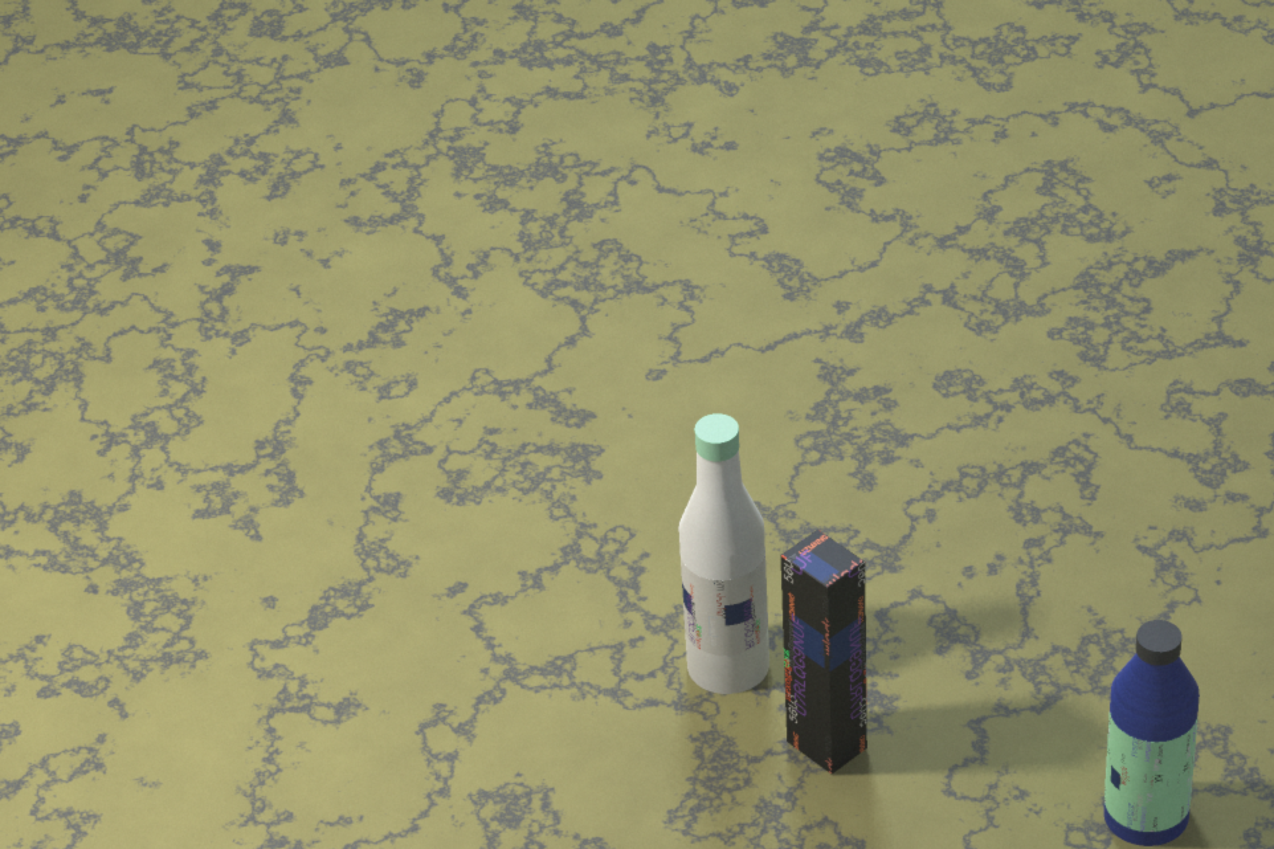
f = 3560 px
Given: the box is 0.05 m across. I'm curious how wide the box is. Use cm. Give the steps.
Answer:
True span ≈ 5.0 cm (given)
Answer: 5.0 cm
